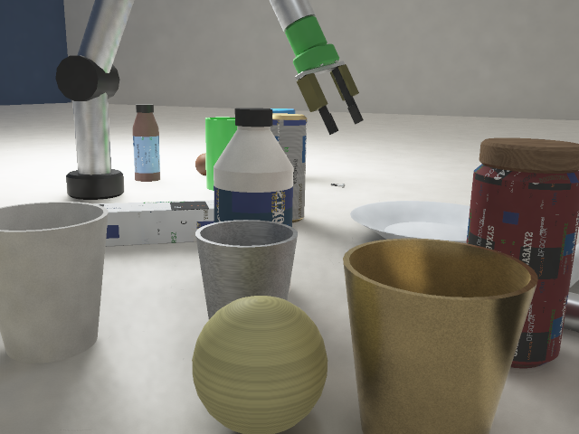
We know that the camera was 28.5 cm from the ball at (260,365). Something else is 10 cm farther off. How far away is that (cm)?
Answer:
38.5
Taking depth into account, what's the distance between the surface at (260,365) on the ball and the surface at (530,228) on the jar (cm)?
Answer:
21.4
